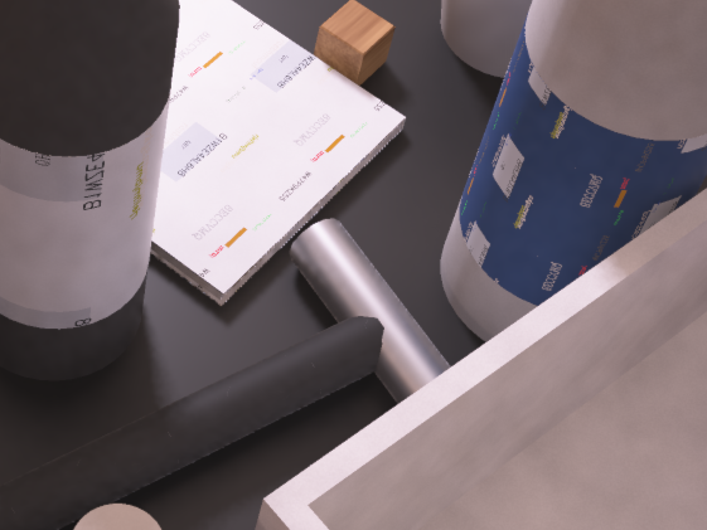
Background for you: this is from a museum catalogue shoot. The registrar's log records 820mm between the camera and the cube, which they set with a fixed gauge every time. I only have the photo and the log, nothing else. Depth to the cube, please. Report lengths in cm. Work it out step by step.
Distance from the camera = 82.0 cm, as given
So the depth is 82.0 cm.
